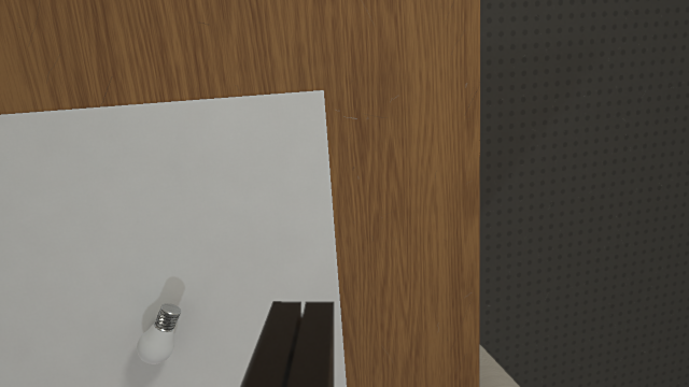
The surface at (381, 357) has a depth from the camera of 37 centimeters.
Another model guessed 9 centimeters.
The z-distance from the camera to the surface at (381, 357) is 37 centimeters.
